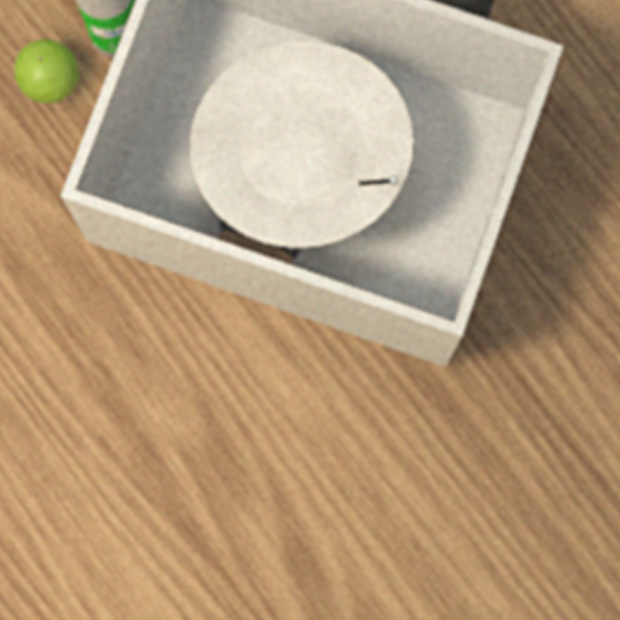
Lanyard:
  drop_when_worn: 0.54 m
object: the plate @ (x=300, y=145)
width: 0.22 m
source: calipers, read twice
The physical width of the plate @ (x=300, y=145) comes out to 0.22 m.
